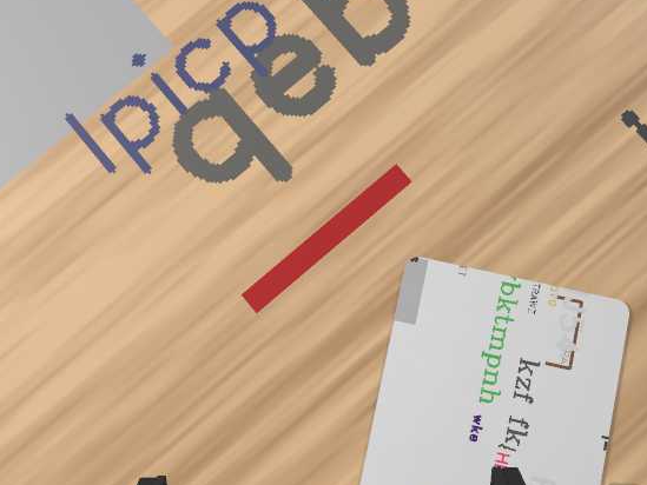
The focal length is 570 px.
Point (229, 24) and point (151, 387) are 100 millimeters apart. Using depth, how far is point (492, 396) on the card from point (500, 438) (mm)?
11 millimeters.
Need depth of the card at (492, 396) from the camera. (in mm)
144 millimeters.
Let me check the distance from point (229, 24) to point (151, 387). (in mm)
100 millimeters.
